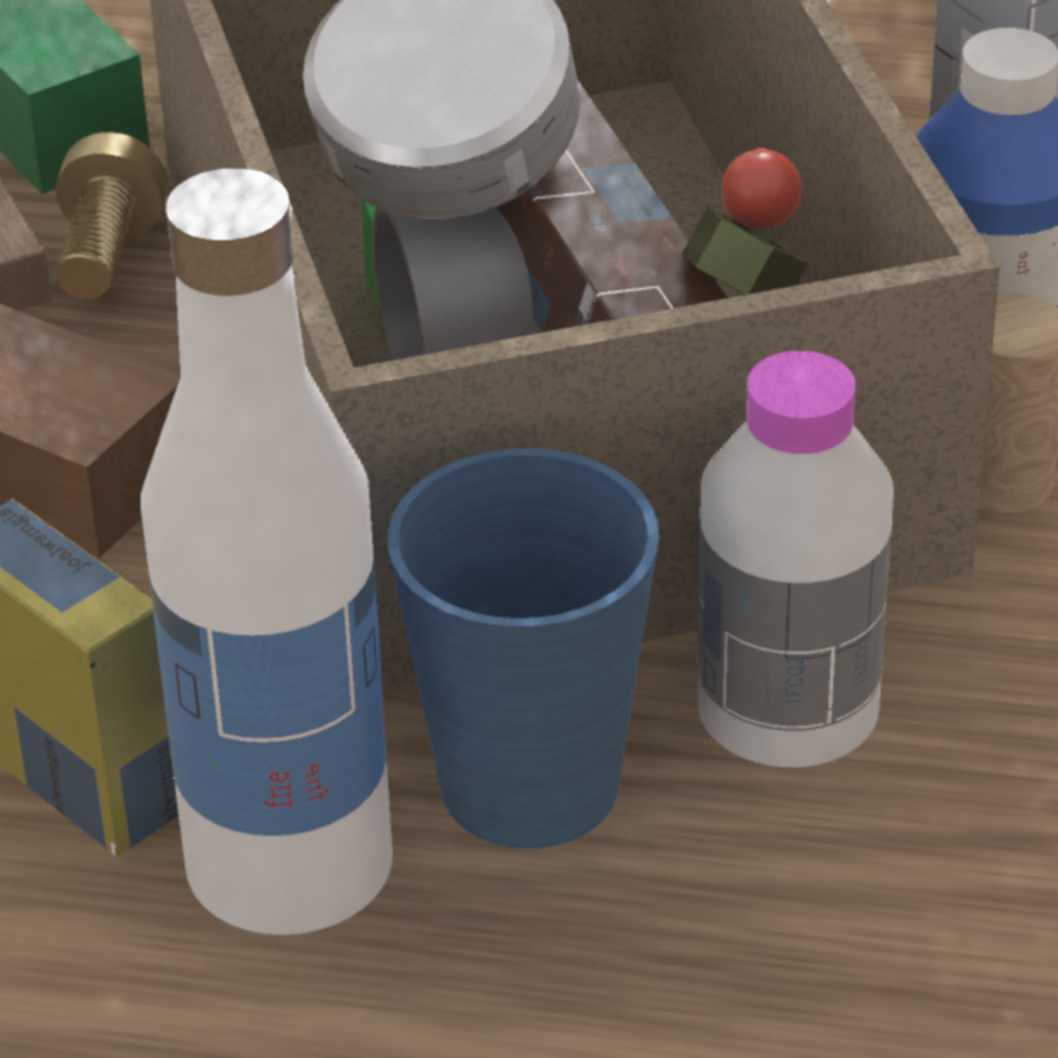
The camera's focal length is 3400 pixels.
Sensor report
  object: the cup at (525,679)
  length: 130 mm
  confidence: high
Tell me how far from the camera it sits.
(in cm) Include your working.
True span: about 13.0 cm (given)
Edges: (475, 835), (537, 450)
Span in the image = sqrt((537 - 475)^2 + (835 - 450)^2) = 390 px
Distance = focal length * true span / span in the image = 3400 * 13.0 / 390 = 113.3 cm
